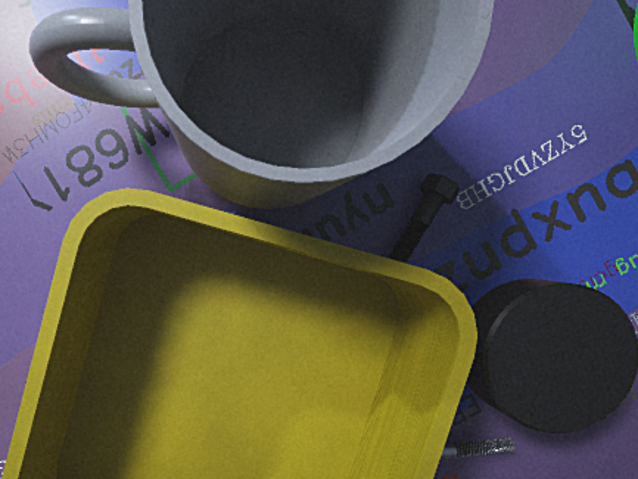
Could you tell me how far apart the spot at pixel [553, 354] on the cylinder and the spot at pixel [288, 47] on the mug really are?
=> 0.155 m
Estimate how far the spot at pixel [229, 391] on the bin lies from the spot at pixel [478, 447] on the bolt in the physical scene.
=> 0.105 m
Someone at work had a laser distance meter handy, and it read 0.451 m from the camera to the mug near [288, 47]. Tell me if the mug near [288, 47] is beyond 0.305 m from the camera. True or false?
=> true
